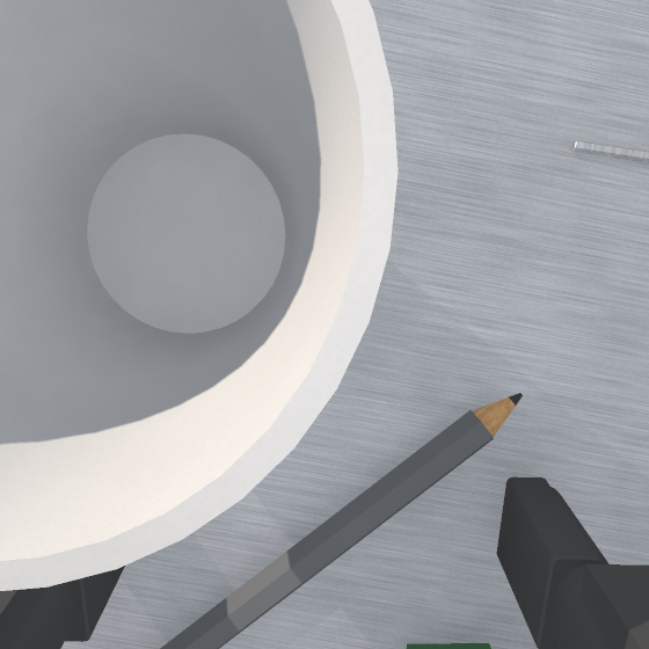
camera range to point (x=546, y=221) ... 14 centimetres
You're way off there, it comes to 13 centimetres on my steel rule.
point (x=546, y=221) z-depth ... 13 centimetres
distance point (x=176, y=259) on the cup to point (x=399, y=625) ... 11 centimetres
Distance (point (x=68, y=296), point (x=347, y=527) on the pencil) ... 8 centimetres
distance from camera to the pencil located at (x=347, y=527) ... 13 centimetres
